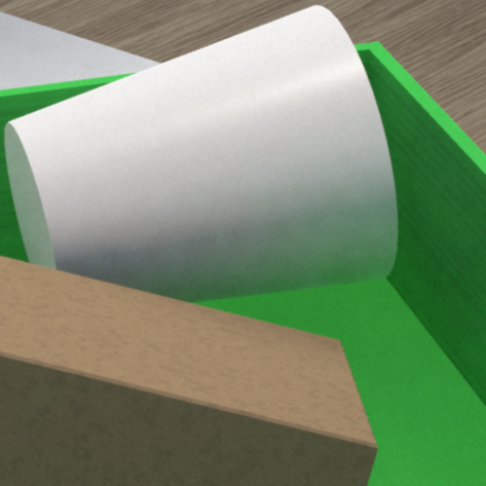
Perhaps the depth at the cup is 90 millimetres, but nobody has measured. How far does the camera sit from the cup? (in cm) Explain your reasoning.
Real size: about 7.0 cm
Endpoints: (172, 60), (231, 297)
Apparent size = sqrt((231 - 172)^2 + (297 - 60)^2) = 244 px
Focal length: about 2450 px
Distance from the camera = focal length * real size / apparent size = 2450 * 7.0 / 244 = 70.3 cm
